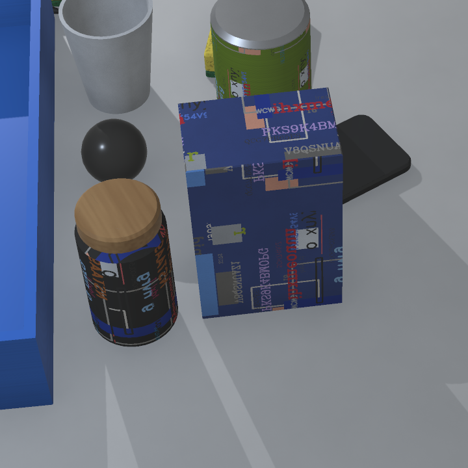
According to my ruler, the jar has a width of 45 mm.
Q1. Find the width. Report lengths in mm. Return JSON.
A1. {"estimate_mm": 45}

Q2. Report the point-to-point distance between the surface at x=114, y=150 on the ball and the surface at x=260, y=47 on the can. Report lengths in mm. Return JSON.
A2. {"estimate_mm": 102}

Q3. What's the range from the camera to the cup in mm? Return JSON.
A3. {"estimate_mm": 840}

